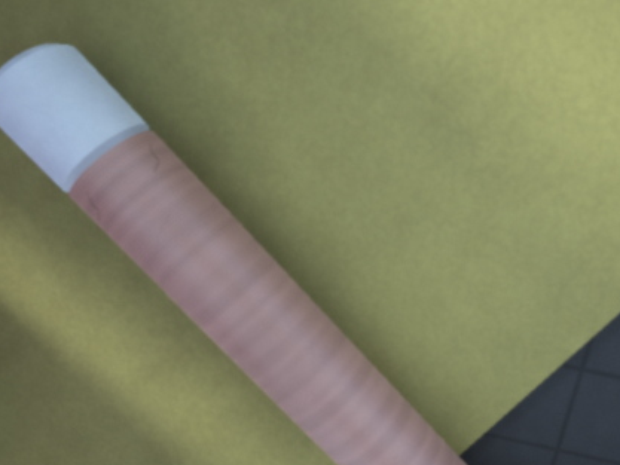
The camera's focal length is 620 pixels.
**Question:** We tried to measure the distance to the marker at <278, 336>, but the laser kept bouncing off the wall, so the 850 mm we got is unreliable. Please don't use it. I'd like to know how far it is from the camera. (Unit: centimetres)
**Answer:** About 7.5 cm

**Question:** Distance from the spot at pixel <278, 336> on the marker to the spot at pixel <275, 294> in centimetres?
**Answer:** About 0.5 cm

